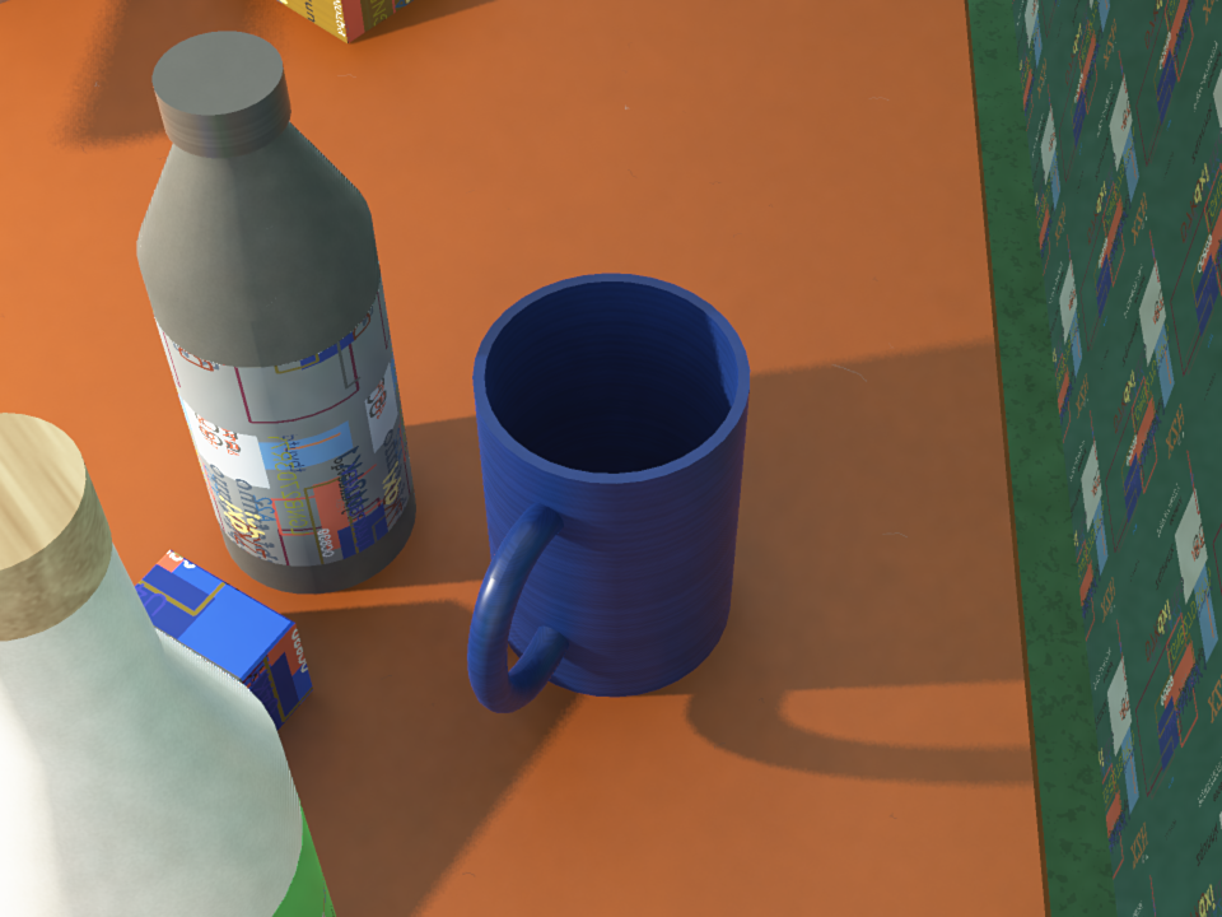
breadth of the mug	67 mm.
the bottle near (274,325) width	58 mm.
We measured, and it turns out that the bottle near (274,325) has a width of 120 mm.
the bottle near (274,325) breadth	120 mm.
